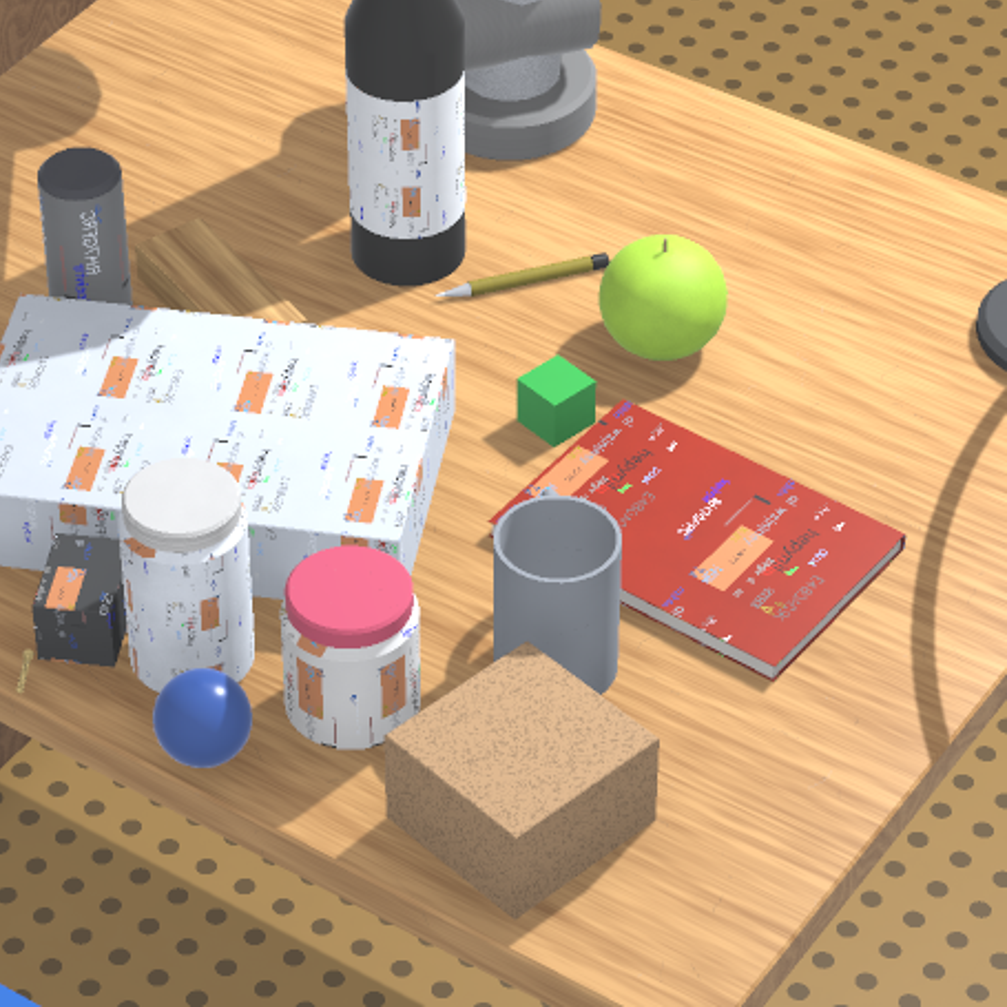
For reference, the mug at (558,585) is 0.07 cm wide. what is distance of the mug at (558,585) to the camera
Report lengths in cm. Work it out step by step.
0.07 cm can't be right, so I'll go by the picture.
Actual size ≈ 7.0 cm
Endpoints: (494, 592), (618, 592)
Size in pixels = 618 - 494 = 124 px
Focal length ≈ 3710 px
Depth = focal length · actual size / size in pixels = 3710 · 7.0 / 124 = 209.4 cm
